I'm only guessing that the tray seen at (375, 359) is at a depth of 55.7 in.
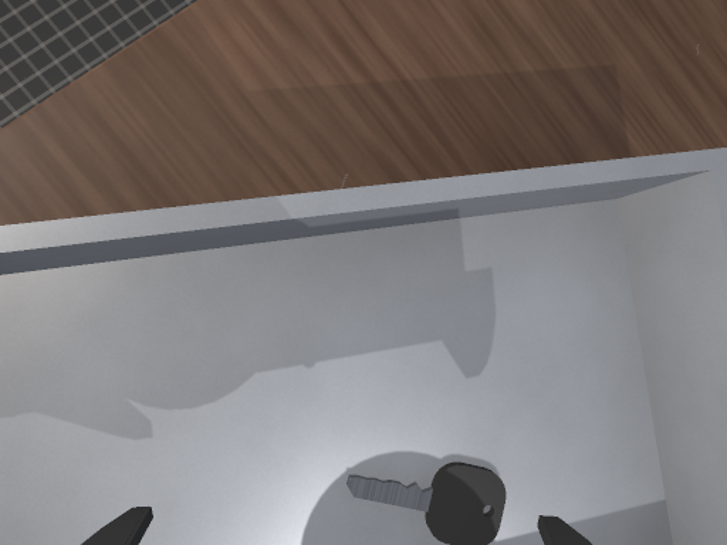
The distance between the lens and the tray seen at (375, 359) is 6.1 in.
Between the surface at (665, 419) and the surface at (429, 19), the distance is 6.6 in.
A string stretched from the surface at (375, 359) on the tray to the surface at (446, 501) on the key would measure 2.1 in.
